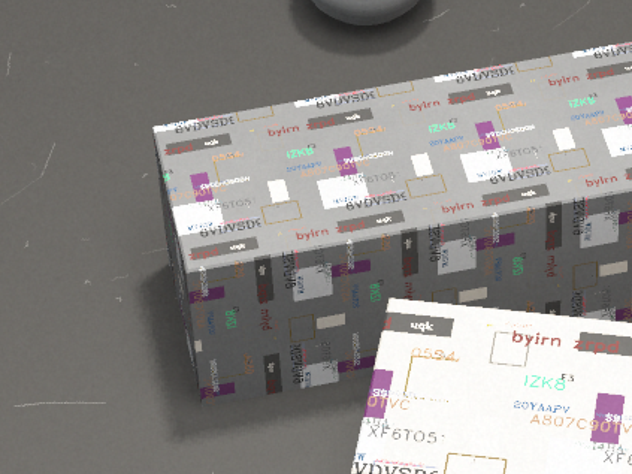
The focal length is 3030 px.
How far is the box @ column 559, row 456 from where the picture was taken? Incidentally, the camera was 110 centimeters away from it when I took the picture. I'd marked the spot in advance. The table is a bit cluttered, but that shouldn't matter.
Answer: 110 centimeters
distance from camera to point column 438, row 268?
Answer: 118.3 centimeters
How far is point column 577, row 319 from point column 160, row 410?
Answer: 18 centimeters
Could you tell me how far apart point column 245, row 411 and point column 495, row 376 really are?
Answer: 12.9 centimeters
